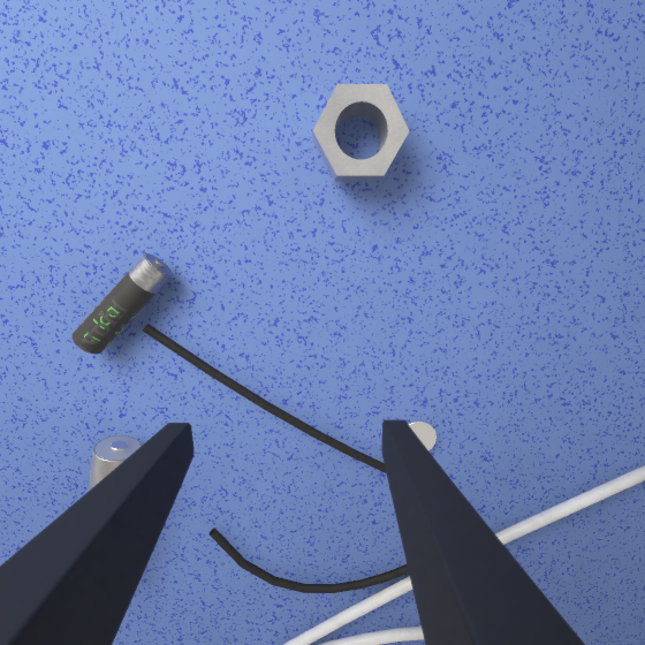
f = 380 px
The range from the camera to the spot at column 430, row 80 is 16cm.
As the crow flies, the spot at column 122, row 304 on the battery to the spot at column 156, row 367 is 4cm.
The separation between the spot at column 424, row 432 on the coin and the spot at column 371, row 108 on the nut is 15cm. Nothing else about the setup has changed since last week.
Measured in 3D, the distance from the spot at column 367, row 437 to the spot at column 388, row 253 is 9cm.
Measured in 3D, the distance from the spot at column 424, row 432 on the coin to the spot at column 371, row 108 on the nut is 15cm.
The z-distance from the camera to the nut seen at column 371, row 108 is 15cm.
